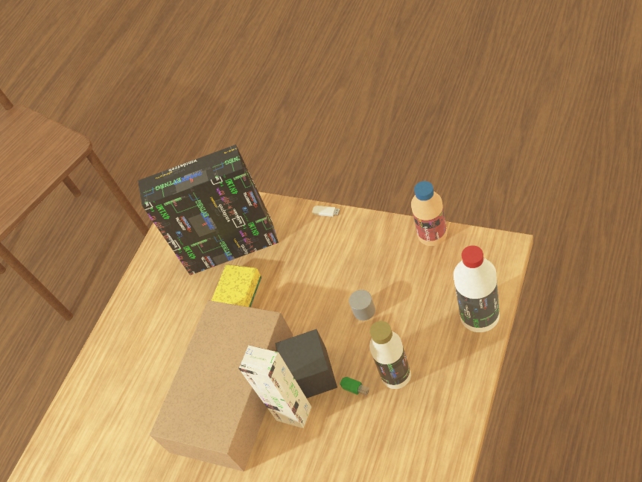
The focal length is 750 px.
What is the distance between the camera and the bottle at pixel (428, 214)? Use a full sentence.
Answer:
Relative to the camera, the bottle at pixel (428, 214) sits at a depth of 47.8 inches.
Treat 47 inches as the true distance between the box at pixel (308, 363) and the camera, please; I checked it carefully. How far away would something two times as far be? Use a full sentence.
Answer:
That would be 94 inches.
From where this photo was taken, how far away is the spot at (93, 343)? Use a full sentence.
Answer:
The z-distance from the camera to the spot at (93, 343) is 55.1 inches.
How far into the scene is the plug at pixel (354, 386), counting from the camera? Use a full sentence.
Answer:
In camera coordinates, the plug at pixel (354, 386) has a depth of 47.8 inches.
